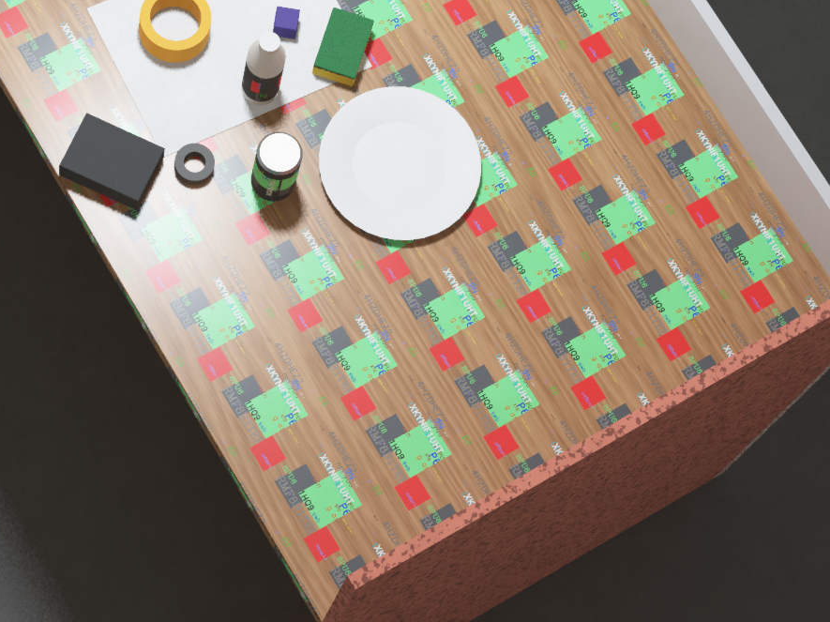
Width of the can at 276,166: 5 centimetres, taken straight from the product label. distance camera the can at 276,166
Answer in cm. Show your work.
Real size = 5.0 cm (from the question)
Edges: (255, 161), (297, 172)
Size in pixels = √((297 − 255)² + (172 − 161)²) = 43 px
Focal length ≈ 2670 px
Depth = focal length × real size ÷ size in pixels = 2670 × 5.0 ÷ 43 = 310.5 cm
